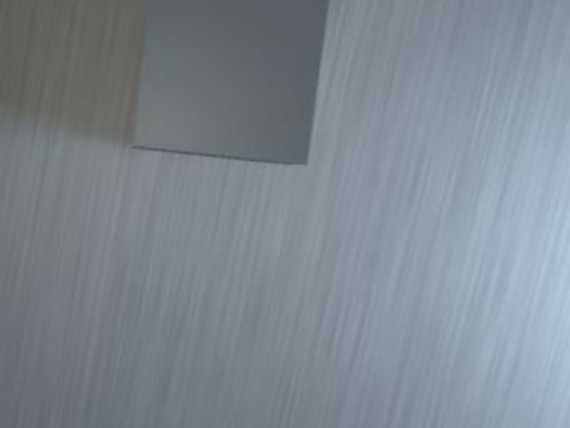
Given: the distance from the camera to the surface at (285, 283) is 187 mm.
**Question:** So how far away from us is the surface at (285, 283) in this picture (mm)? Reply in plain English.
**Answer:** The camera depth at the surface at (285, 283) is 187 mm.

